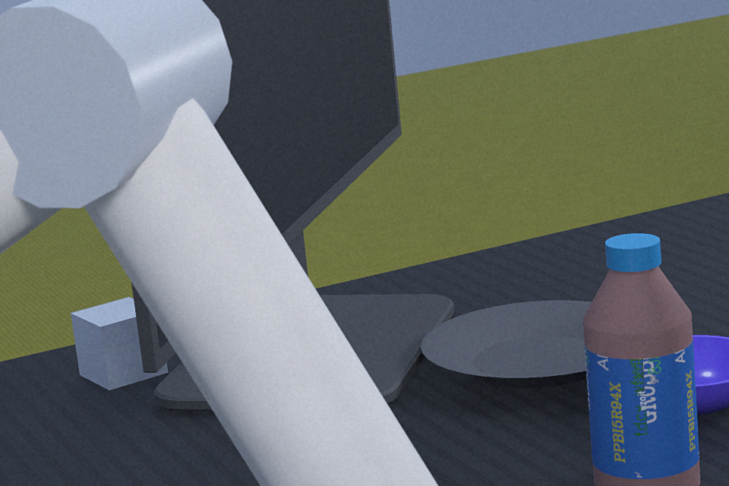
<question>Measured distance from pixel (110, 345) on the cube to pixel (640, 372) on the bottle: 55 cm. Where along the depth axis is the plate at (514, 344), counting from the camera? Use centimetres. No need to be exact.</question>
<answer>168 cm</answer>
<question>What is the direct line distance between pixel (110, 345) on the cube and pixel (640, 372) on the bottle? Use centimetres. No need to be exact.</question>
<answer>55 cm</answer>
